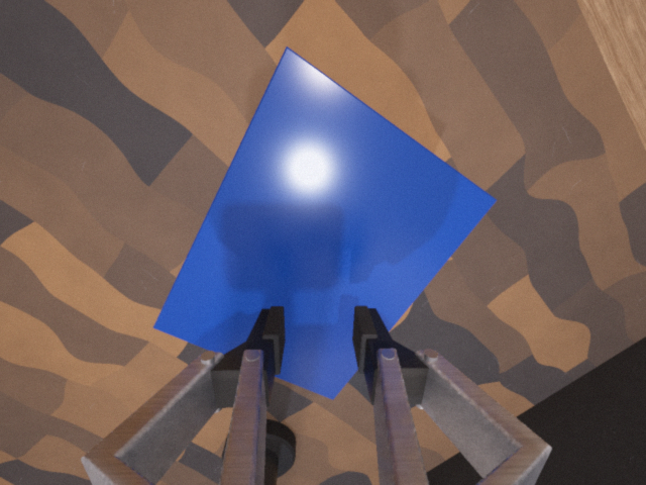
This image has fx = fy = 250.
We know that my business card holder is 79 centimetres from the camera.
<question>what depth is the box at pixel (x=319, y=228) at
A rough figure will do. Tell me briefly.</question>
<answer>The box at pixel (x=319, y=228) has a depth from the camera of 14 centimetres.</answer>
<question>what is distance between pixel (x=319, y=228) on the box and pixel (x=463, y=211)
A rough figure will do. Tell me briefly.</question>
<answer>A string stretched from pixel (x=319, y=228) on the box to pixel (x=463, y=211) would measure 8 centimetres.</answer>
